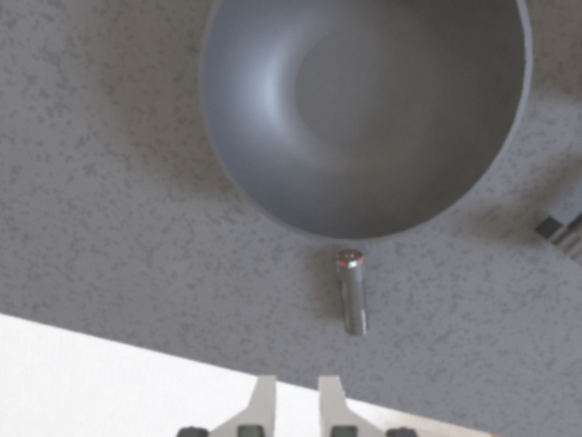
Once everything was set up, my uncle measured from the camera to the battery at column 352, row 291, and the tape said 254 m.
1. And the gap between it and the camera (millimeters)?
It looks closer to 254 millimetres, so I'd double-check that 254 m.
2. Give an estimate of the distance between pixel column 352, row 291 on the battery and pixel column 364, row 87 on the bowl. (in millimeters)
approx 135 millimetres
